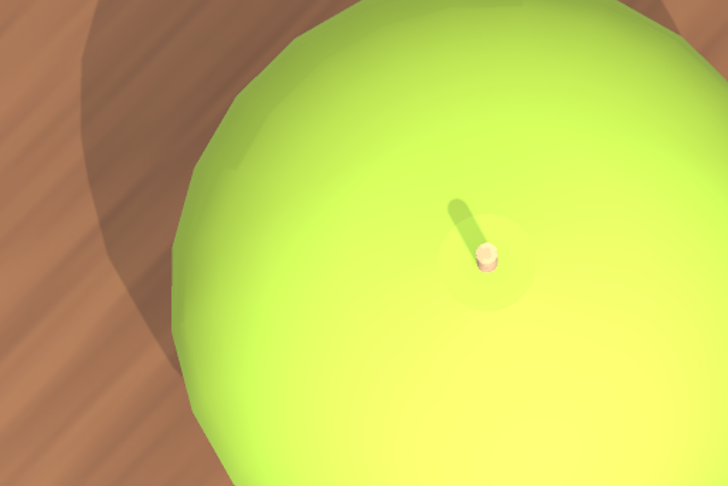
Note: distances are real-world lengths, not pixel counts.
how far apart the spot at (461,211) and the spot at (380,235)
approximately 1 cm
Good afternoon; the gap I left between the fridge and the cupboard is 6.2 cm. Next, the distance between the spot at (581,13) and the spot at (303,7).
approximately 7 cm
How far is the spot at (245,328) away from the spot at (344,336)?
approximately 1.5 cm
